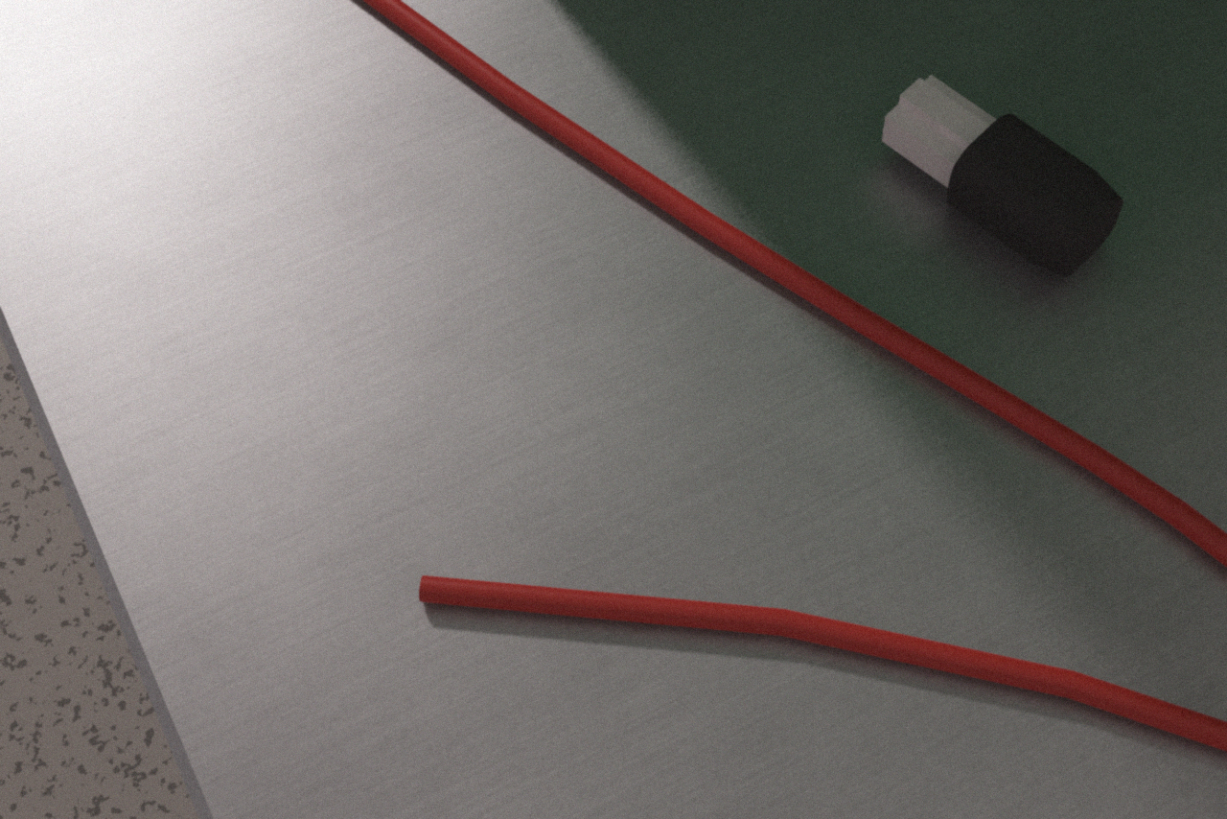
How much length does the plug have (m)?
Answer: 0.04
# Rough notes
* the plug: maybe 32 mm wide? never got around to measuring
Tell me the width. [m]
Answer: 0.017
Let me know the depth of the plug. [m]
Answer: 0.287
